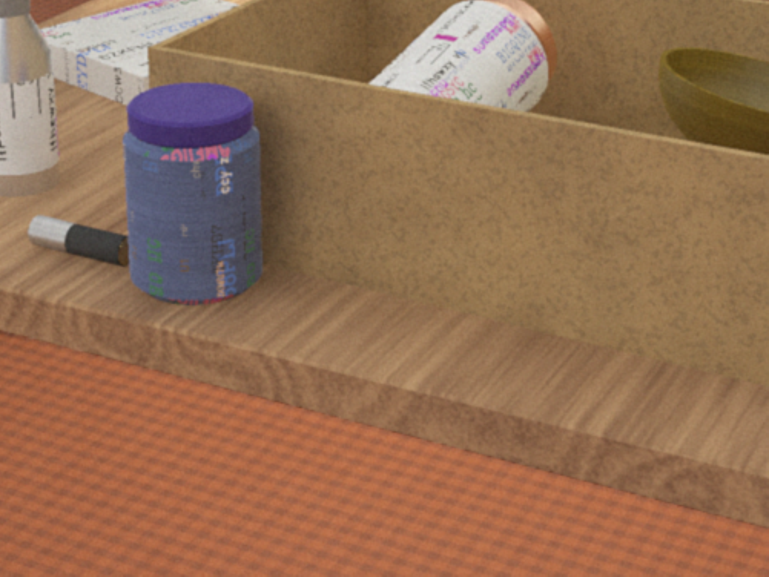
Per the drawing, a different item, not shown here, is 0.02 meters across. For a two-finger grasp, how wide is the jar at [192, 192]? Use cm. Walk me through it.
Depth ~ 98.2 cm
Edges: (125, 197), (260, 190)
Apparent span = sqrt((260 - 125)**2 + (197 - 190)**2) = 135 px
Focal length ~ 1790 px
True span = depth * apparent span / focal length = 98.2 * 135 / 1790 = 7.4 cm
